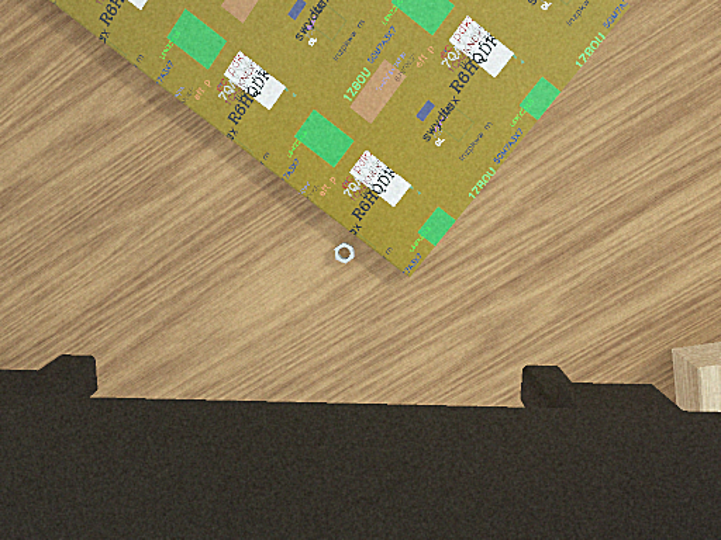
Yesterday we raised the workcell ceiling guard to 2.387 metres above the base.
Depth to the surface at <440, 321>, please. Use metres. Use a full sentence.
The surface at <440, 321> has a depth from the camera of 0.33 metres.
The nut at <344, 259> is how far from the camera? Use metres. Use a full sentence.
Along the camera's viewing axis, the nut at <344, 259> is 0.321 metres out.
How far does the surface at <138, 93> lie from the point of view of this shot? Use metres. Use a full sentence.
The surface at <138, 93> has a depth from the camera of 0.317 metres.
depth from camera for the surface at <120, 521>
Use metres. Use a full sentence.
Seen from the camera, the surface at <120, 521> lies at a depth of 0.061 metres.
